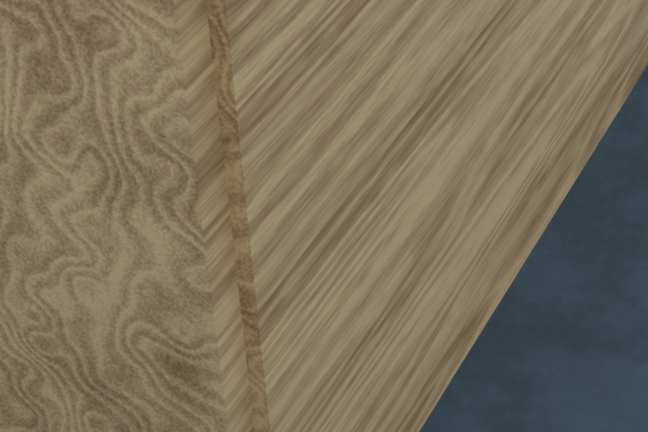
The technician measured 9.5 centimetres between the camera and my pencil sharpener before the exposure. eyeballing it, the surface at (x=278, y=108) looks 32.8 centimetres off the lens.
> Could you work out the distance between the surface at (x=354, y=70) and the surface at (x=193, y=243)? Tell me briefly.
Around 5.2 centimetres, point to point.
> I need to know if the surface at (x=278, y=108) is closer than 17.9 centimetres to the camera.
no
